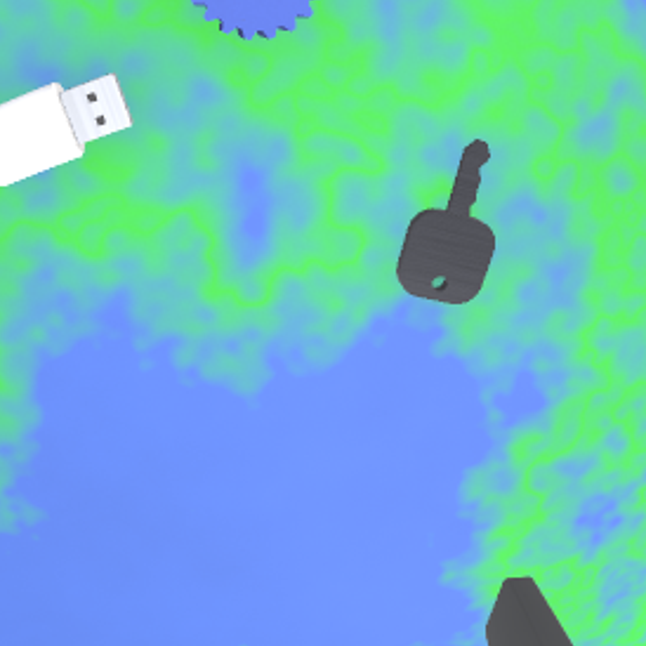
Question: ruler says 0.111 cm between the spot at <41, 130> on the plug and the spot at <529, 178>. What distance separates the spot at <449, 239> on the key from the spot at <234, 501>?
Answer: 0.095 m.

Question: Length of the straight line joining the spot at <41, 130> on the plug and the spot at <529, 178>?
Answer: Roughly 0.111 m. The 0.111 cm figure must have the wrong number or unit.

